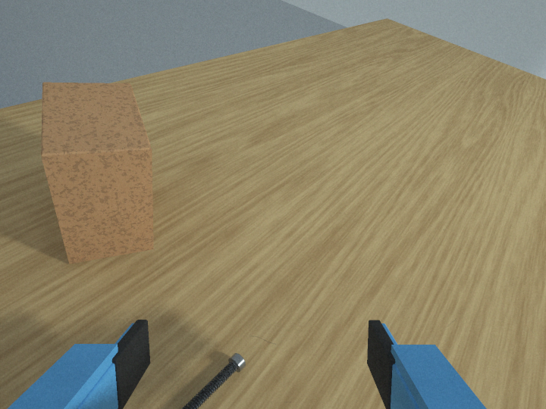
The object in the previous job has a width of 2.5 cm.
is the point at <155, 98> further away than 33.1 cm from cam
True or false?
true
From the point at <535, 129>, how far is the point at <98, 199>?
roughly 66.2 cm
